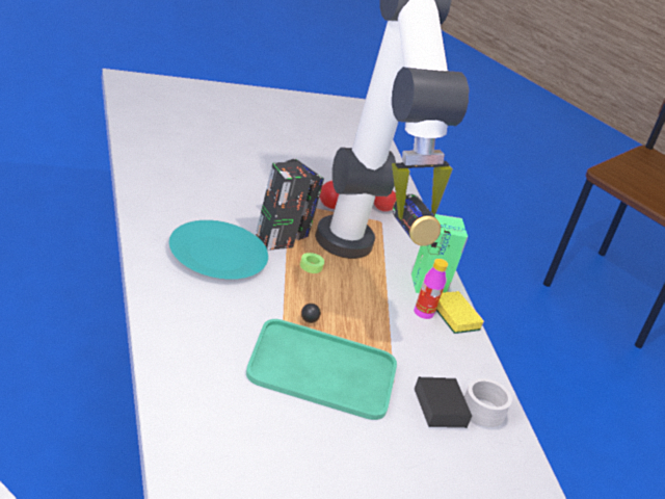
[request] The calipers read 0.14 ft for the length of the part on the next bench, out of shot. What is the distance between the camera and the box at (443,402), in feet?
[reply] 7.5 ft
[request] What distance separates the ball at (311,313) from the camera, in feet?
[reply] 8 ft
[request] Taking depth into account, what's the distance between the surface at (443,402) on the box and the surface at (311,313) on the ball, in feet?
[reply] 1.1 ft
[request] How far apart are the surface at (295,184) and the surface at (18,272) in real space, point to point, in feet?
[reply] 3.9 ft
